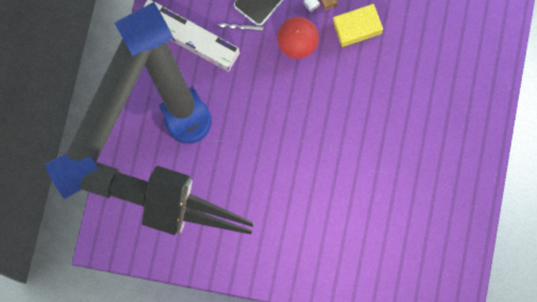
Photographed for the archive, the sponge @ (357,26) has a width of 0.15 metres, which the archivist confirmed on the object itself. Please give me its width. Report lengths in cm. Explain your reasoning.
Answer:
Real span = 15.0 cm (your figure)
No estimate is needed, so the answer is 15.0 cm.
